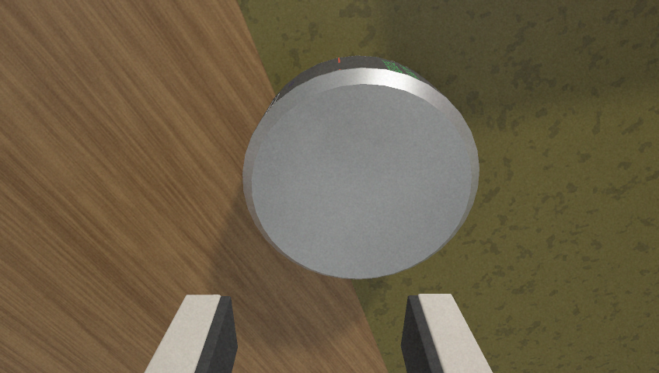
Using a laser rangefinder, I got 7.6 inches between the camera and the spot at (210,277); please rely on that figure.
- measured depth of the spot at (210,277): 7.6 inches
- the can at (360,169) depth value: 4.9 inches
